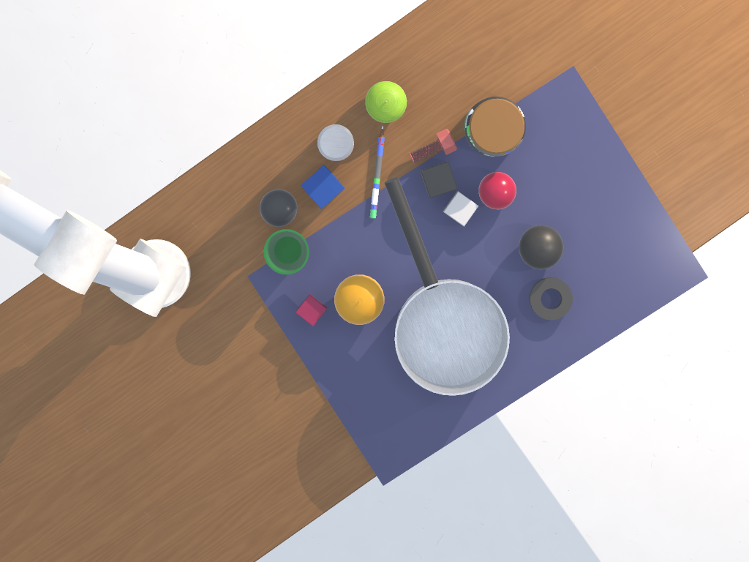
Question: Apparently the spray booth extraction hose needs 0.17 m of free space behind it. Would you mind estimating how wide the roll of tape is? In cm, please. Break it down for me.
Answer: Depth ≈ 328.2 cm
Edge pixels: (529, 298), (572, 298)
Size in the image = 572 - 529 = 43 px
Focal length ≈ 2170 px
Actual size = depth × size in the image / focal length = 328.2 × 43 / 2170 = 6.5 cm
